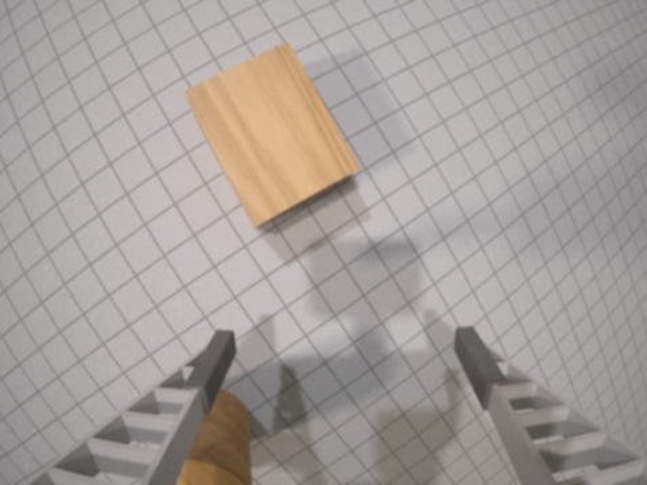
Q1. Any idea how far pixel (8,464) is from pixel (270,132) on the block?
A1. 23.2 cm

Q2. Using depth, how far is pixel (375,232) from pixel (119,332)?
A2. 13.3 cm

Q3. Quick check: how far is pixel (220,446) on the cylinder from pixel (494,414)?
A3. 9.4 cm

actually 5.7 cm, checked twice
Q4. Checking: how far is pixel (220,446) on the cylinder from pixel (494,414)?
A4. 5.7 cm

